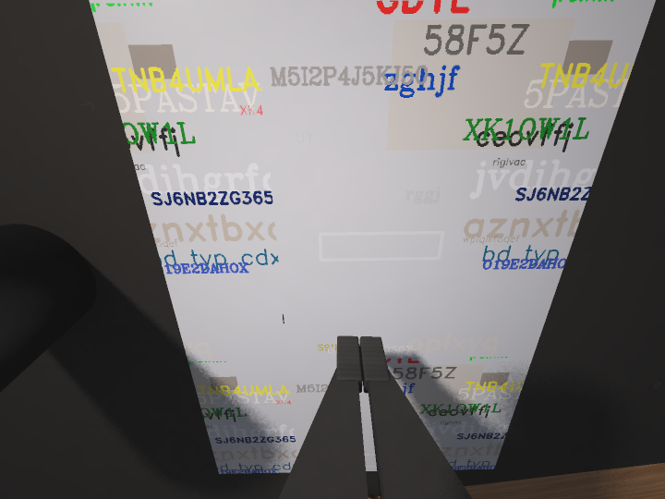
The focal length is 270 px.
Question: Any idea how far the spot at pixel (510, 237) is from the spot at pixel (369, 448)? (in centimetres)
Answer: 17.4

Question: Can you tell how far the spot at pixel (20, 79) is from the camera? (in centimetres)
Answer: 10.9

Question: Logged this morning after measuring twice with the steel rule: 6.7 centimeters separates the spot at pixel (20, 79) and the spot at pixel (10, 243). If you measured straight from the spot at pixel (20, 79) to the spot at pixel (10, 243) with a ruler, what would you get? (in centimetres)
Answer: 6.7

